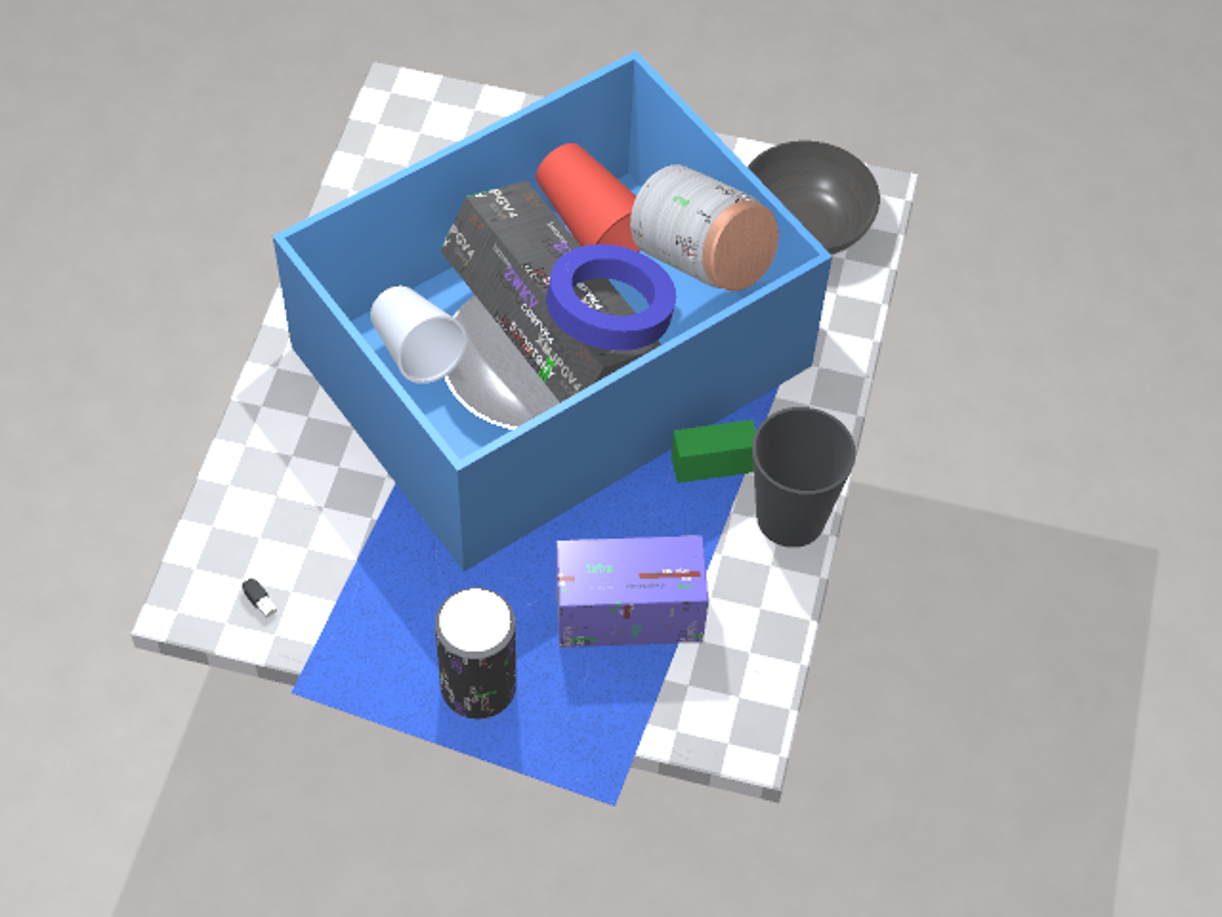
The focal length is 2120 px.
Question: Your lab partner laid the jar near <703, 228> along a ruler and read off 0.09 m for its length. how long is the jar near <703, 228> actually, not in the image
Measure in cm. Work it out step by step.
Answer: Actual size = 9.0 cm (as stated)
No estimate is needed, so the answer is 9.0 cm.
